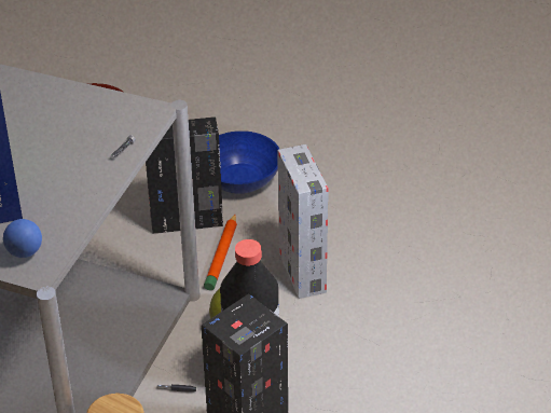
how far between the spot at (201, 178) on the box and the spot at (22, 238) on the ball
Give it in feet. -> approximately 1.6 feet
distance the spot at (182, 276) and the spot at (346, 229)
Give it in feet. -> approximately 0.8 feet
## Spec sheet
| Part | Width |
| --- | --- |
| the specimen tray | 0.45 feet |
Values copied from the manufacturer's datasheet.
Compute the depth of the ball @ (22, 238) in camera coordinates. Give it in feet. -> approximately 4.6 feet
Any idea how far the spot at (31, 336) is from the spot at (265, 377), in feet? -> approximately 1.2 feet
